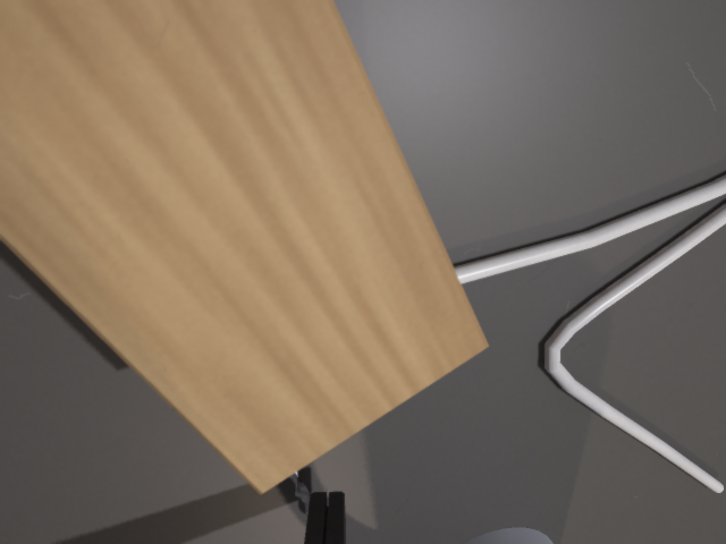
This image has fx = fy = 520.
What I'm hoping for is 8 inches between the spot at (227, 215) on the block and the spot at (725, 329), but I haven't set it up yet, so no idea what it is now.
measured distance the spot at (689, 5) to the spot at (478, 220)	3 inches
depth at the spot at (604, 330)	6 inches
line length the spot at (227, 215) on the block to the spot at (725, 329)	7 inches
